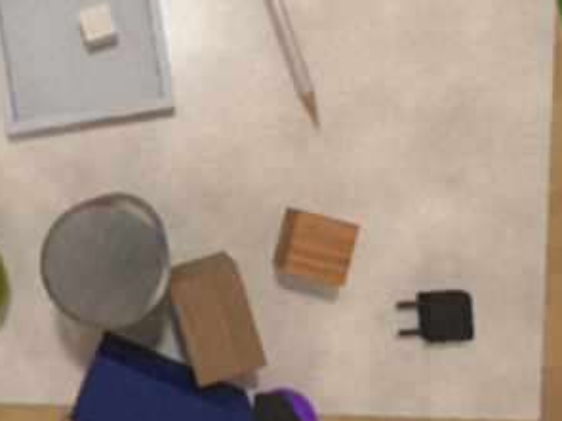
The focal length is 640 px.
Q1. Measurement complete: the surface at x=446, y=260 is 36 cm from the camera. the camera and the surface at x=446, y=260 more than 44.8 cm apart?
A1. No.

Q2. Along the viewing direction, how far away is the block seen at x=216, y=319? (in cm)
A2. Approximately 28.7 cm.

